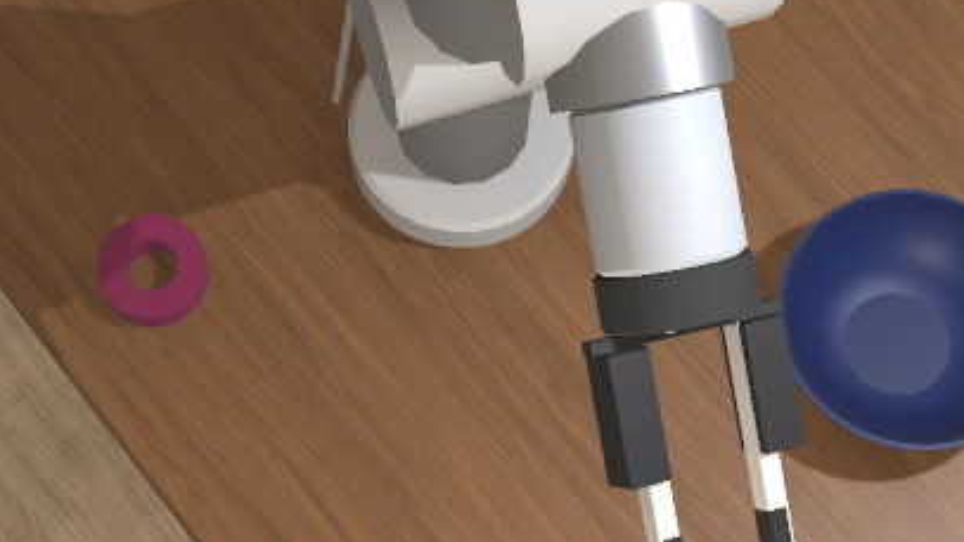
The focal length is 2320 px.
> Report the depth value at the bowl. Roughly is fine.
1.4 metres, roughly.
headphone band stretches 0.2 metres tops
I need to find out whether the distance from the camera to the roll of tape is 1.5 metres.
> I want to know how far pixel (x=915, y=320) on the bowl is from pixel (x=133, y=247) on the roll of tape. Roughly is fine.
About 0.5 metres.
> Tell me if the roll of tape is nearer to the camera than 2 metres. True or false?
true
